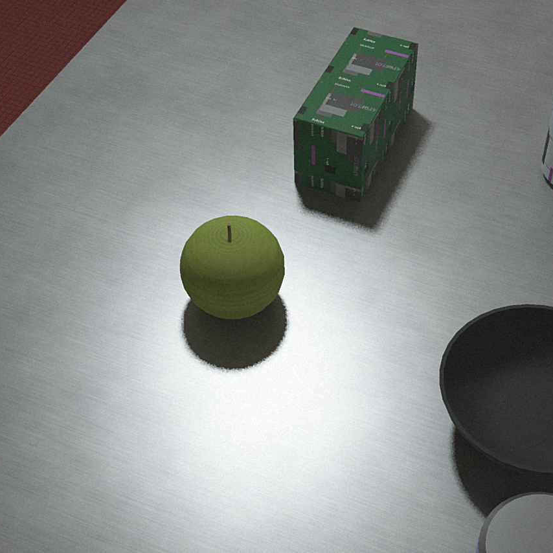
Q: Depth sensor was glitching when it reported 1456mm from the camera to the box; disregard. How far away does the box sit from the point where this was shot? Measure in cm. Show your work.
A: True size ≈ 15.2 cm
Edge pixels: (311, 187), (394, 37)
Apparent size = √((394 − 311)² + (187 − 37)²) = 171 px
Focal length ≈ 1060 px
Depth = focal length × true size / apparent size = 1060 × 15.2 / 171 = 94.2 cm
